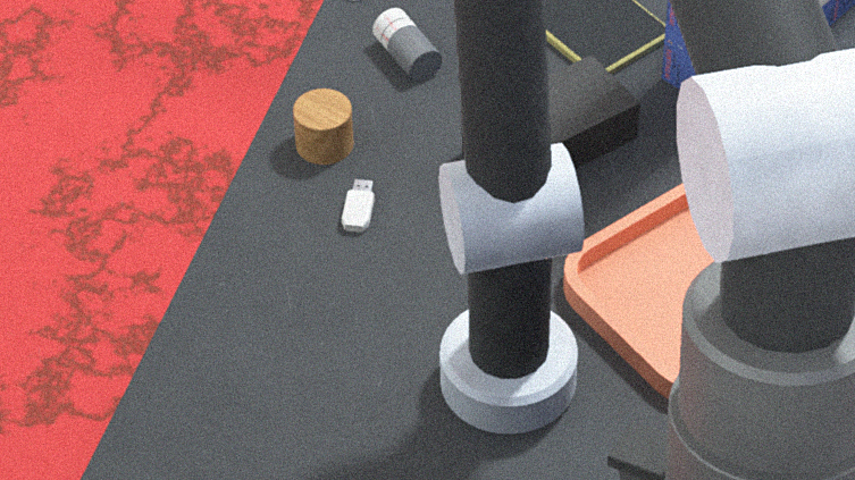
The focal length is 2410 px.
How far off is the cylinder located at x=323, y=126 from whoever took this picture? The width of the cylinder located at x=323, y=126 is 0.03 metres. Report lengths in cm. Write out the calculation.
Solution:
True size = 3.0 cm (from the question)
Edges: (294, 128), (350, 125)
Size in pixels = √((350 - 294)² + (128 - 125)²) = 56 px
Depth = focal length · true size / size in pixels = 2410 · 3.0 / 56 = 129.1 cm
